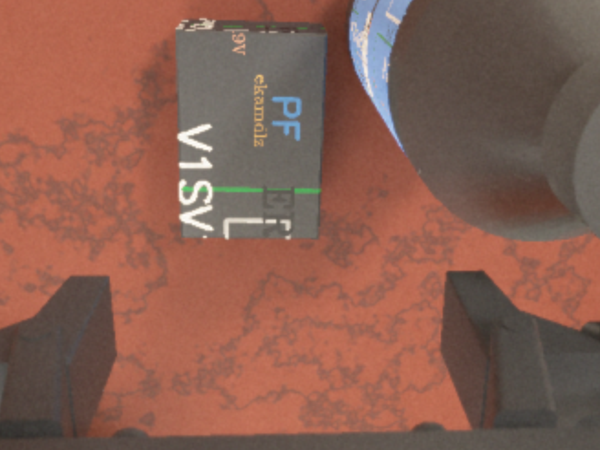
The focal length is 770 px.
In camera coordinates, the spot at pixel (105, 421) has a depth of 294 millimeters.
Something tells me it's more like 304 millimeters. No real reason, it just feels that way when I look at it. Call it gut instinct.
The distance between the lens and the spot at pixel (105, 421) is 294 millimeters.
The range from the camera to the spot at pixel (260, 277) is 274 millimeters.
